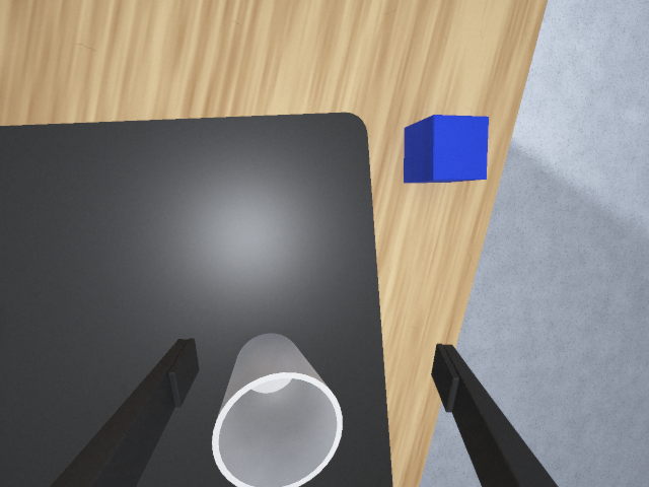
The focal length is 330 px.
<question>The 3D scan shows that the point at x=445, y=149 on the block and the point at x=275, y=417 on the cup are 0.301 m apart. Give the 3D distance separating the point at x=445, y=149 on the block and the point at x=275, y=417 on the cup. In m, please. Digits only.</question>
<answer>0.301</answer>
